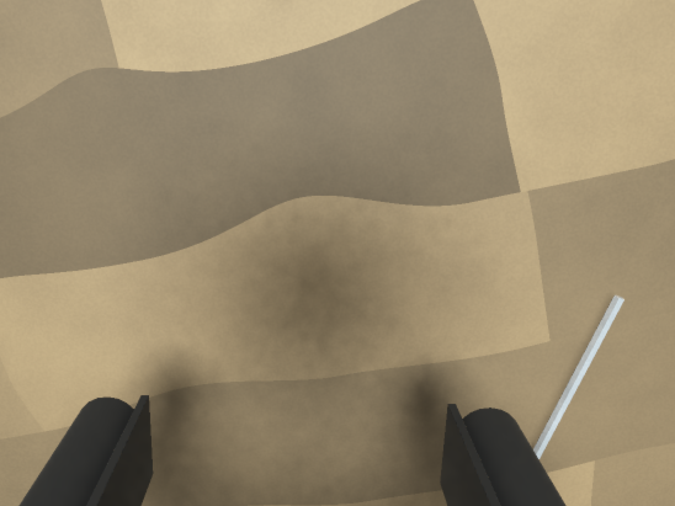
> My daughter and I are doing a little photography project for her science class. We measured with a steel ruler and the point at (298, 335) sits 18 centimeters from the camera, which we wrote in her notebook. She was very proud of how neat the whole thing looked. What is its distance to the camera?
18 centimeters
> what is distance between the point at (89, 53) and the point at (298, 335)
9.4 centimeters
